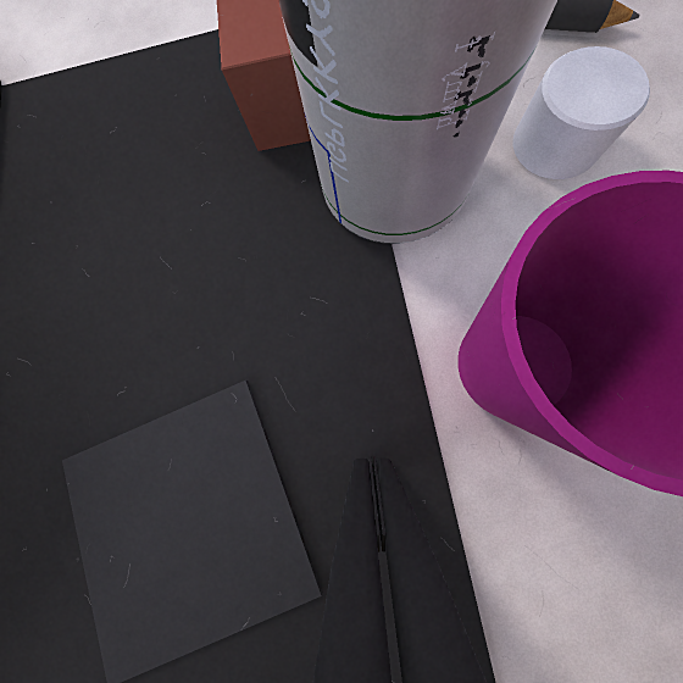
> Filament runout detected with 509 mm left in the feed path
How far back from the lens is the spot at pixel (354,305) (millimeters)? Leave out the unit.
152
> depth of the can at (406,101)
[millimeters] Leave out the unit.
81
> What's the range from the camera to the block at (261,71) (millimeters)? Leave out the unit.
135
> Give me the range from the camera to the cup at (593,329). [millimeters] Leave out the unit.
122
